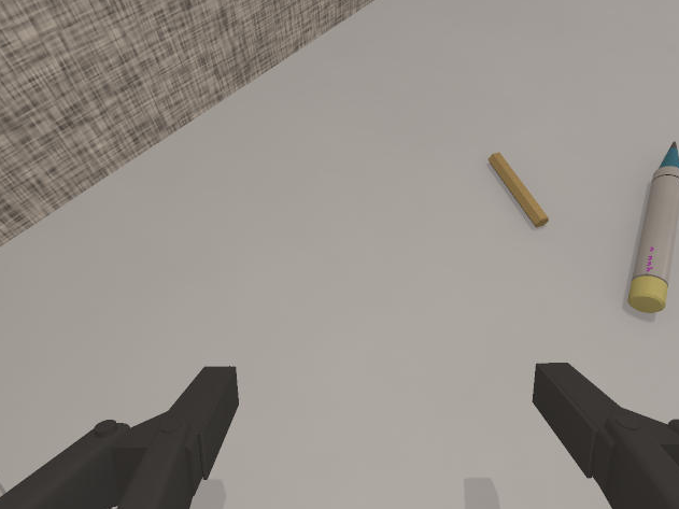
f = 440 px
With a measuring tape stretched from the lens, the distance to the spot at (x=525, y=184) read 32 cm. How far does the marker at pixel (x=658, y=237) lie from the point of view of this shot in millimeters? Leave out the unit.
269
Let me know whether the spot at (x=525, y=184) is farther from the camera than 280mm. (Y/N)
Y
